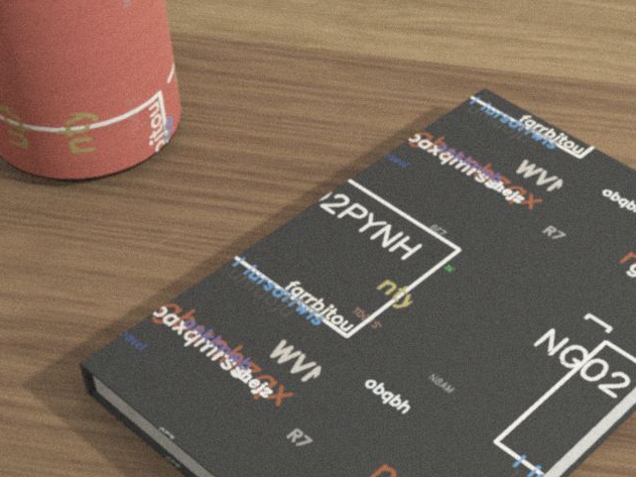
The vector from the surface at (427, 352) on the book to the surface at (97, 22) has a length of 14.4 centimeters.
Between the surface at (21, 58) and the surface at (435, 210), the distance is 13.6 centimeters.
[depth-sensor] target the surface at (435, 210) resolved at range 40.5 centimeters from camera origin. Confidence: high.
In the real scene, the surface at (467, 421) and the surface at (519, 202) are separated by 9.1 centimeters, point to point.
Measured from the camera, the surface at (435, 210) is 40.5 centimeters away.
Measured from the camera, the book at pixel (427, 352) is 36.2 centimeters away.
